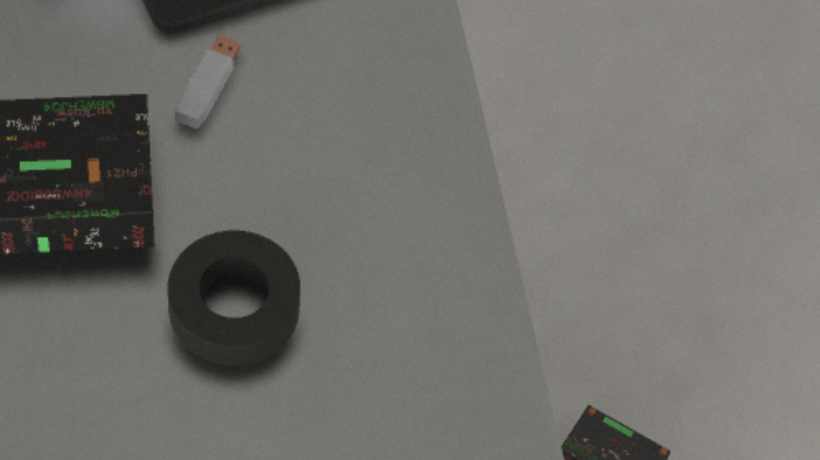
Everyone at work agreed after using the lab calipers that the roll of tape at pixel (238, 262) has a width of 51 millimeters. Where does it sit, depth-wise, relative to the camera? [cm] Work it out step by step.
Real span ~ 5.1 cm (as stated)
Opposite edges: (169, 298), (299, 298)
Apparent span = 299 - 169 = 130 px
Focal length ~ 2360 px
Distance = focal length * real span / apparent span = 2360 * 5.1 / 130 = 92.6 cm
